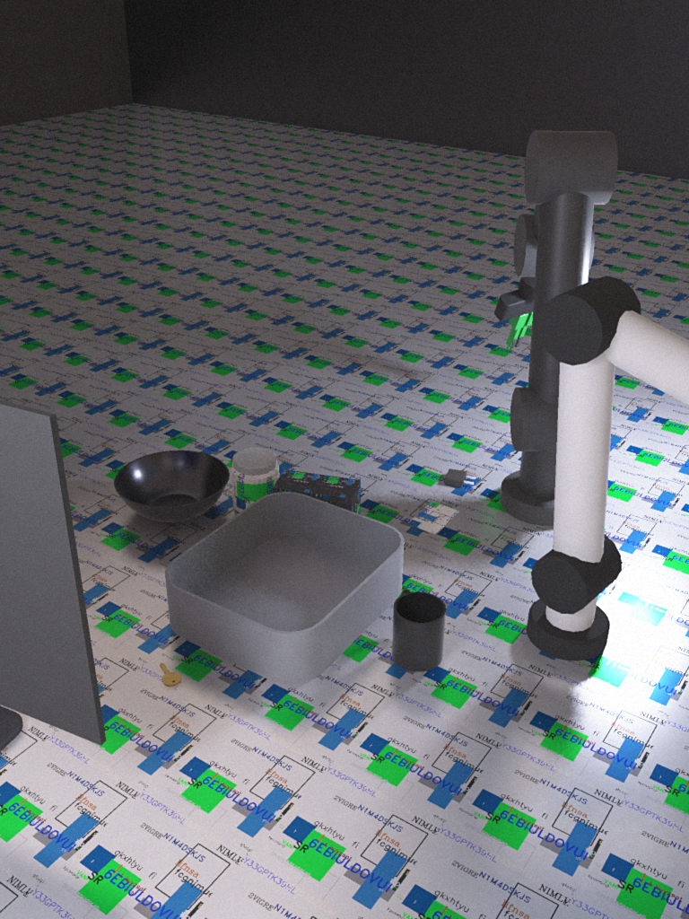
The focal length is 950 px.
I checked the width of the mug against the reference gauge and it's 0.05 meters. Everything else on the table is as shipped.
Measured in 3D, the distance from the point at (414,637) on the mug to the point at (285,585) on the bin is 0.2 meters.
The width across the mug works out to 0.05 meters.
